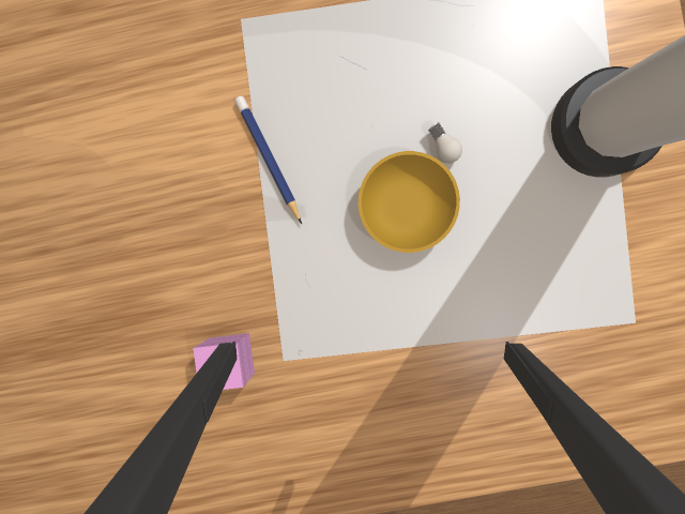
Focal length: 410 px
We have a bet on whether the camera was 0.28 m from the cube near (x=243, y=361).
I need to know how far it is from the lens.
0.351 m
